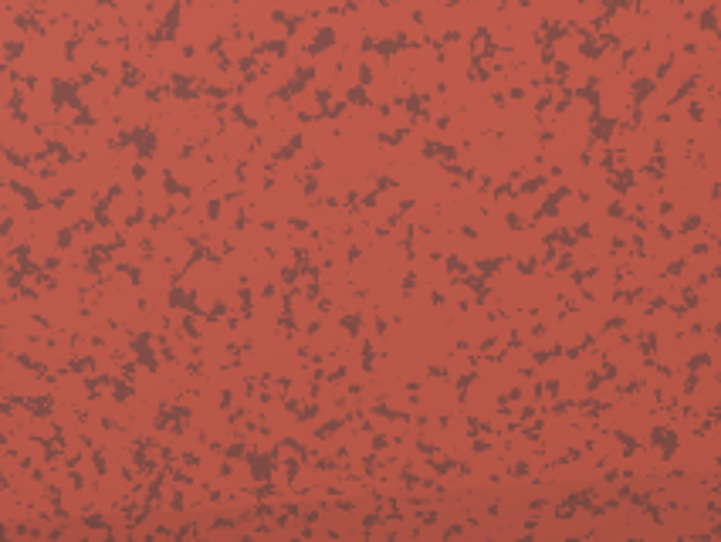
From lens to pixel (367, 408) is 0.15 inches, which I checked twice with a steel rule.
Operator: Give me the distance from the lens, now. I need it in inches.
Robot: About 11 inches, going by the photo. Is 0.15 inches a typo?
